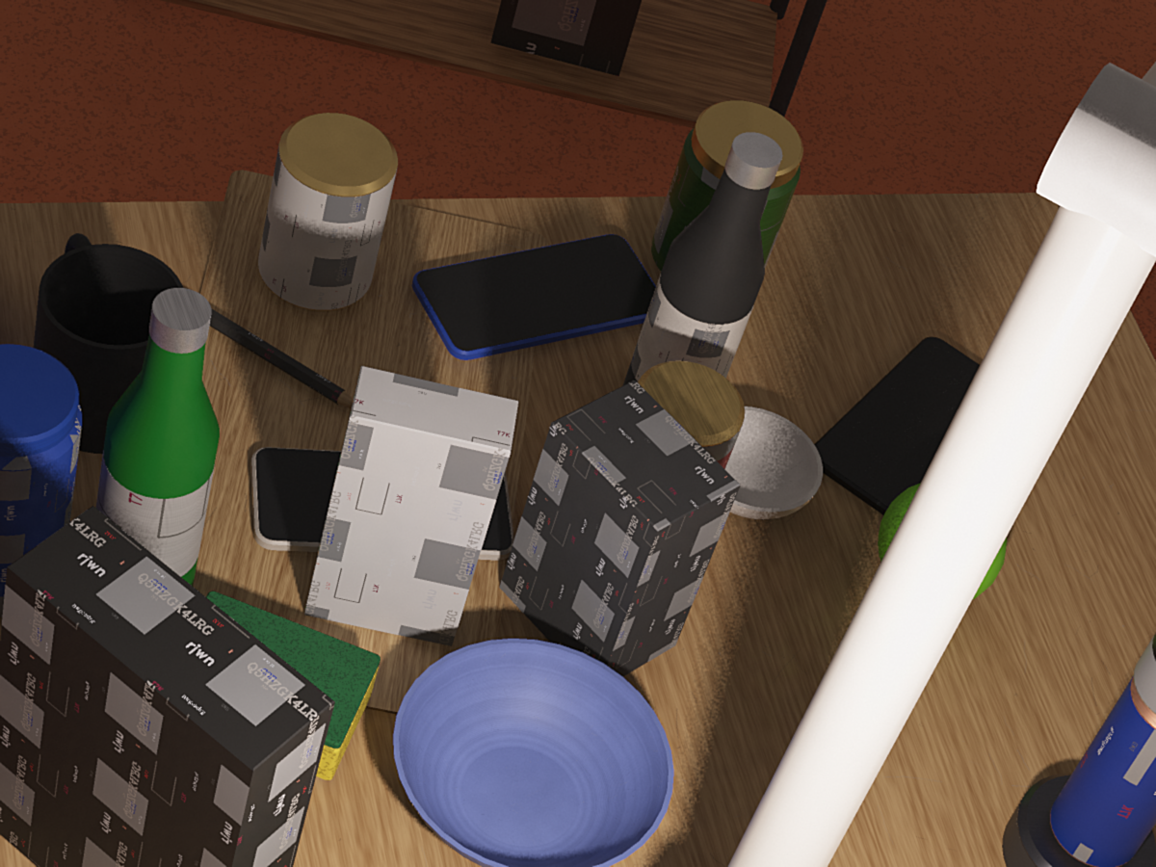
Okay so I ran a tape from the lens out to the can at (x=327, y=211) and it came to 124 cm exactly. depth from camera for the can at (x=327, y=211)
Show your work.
Distance from the camera ≈ 124.0 cm (from the question)
No estimate is needed, so the answer is 124.0 cm.
